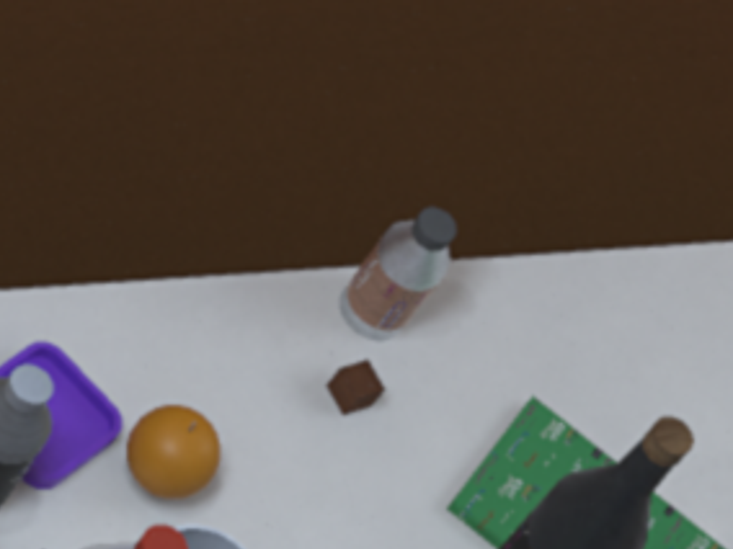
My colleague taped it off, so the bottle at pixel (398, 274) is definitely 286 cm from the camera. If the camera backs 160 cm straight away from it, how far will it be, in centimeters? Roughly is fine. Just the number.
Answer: 446
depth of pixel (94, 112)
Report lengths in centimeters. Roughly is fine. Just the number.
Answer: 309
